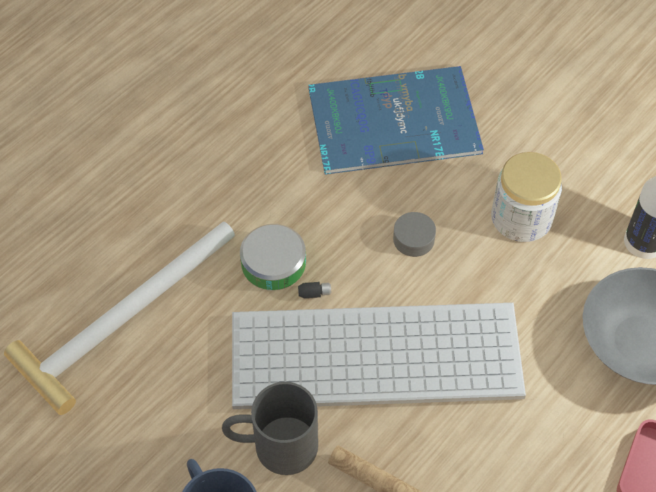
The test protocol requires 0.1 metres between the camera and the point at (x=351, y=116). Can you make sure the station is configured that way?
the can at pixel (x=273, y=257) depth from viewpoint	1.59 metres
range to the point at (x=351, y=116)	1.74 metres
